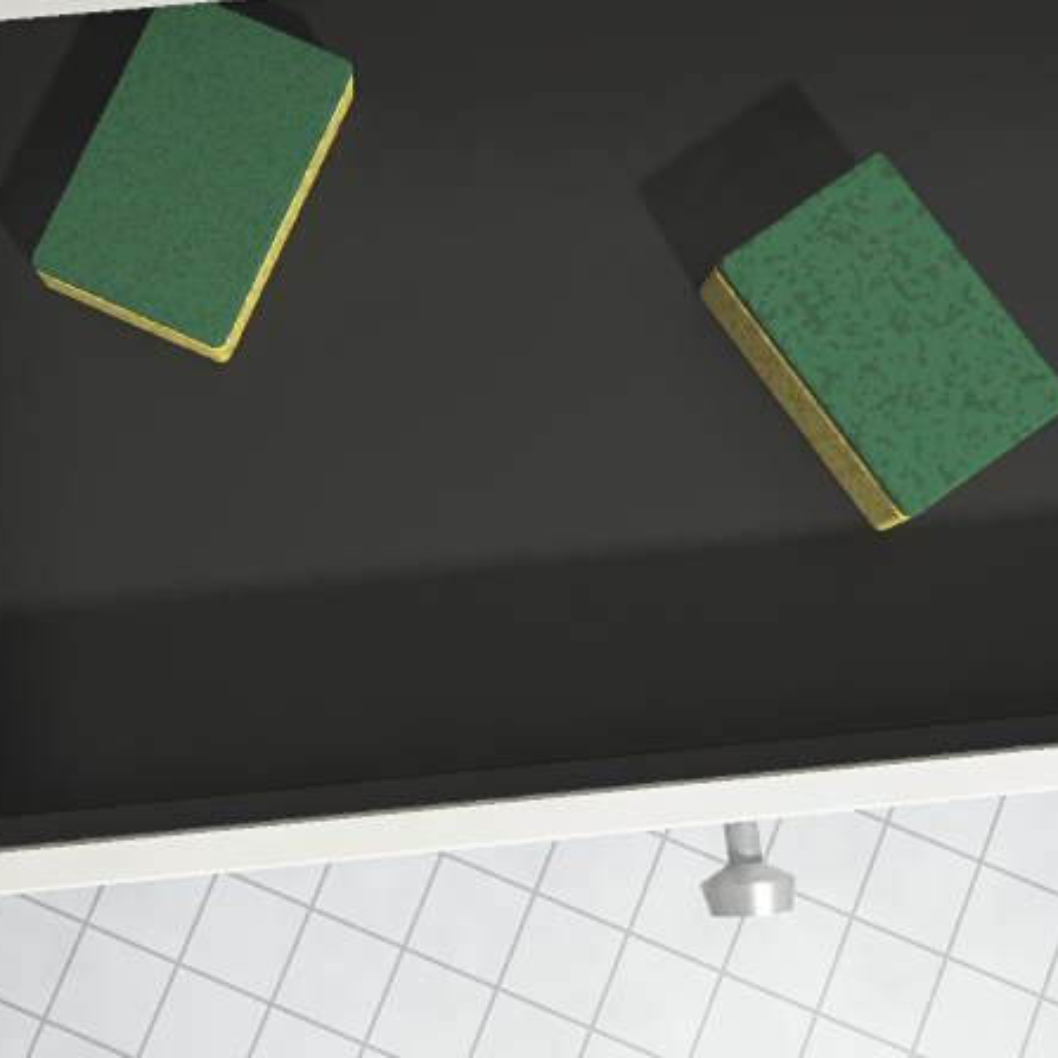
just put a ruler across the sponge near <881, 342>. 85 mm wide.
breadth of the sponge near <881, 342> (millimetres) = 85
